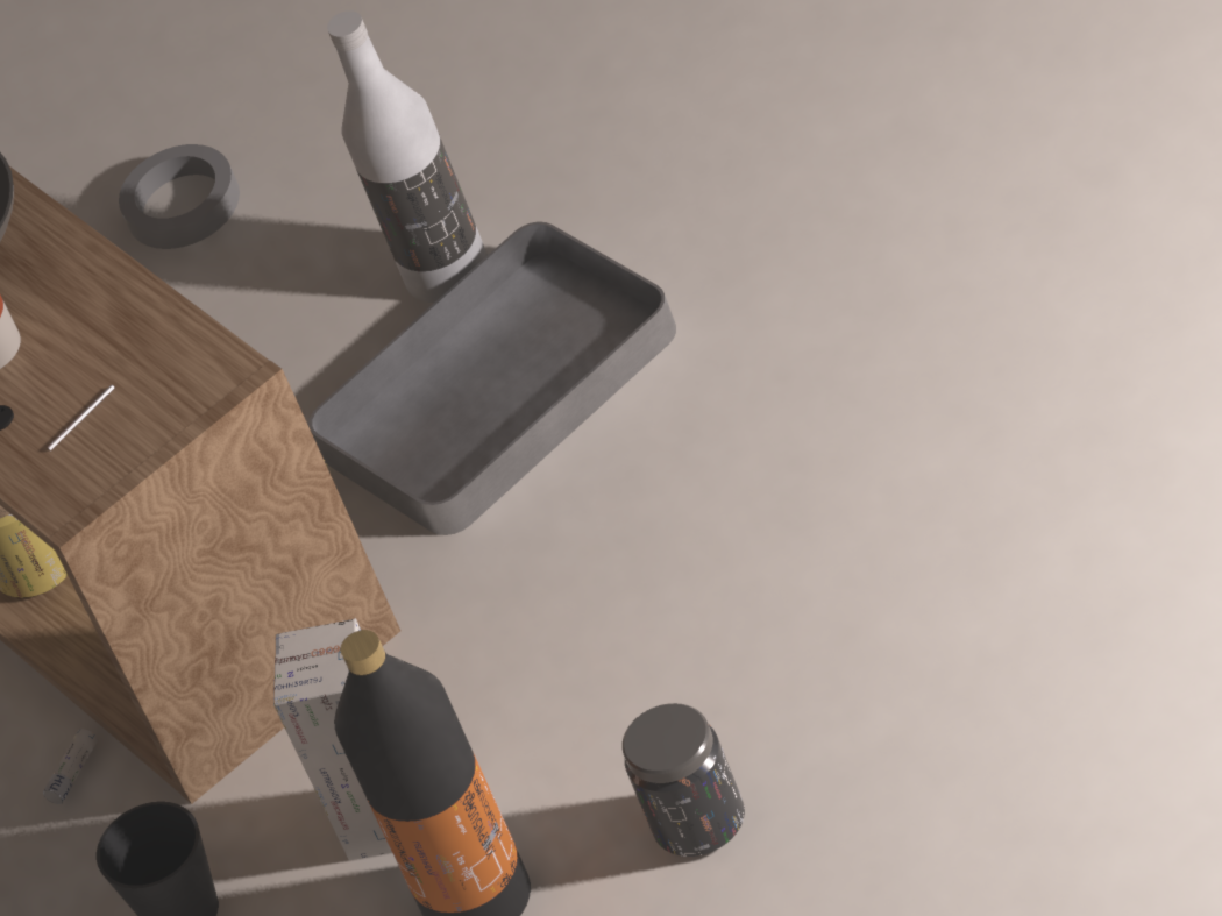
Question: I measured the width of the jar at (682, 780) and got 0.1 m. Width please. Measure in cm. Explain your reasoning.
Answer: Real size: about 10.0 cm (as stated)
So the width is 10.0 cm.
